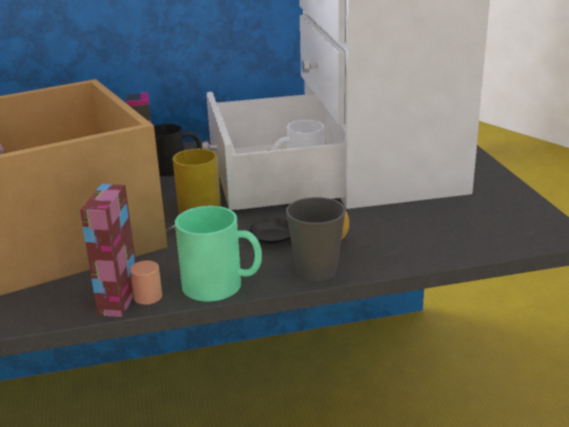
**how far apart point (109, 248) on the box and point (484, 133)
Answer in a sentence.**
I get 259.8 cm.

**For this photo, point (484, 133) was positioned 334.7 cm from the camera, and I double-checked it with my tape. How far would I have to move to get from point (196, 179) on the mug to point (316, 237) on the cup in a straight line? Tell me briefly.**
Straight line: 30.1 cm.

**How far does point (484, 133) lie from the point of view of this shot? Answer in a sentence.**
It's 334.7 cm away.

